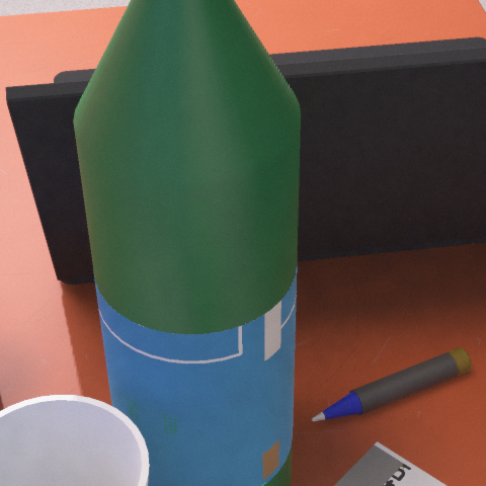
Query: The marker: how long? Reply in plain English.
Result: The true length of the marker, not its pixel size, is 3.9 inches.
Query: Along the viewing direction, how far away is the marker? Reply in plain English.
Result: In camera coordinates, the marker has a depth of 24.1 inches.
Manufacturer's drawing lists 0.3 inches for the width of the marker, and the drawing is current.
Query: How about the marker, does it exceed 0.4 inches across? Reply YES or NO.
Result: NO
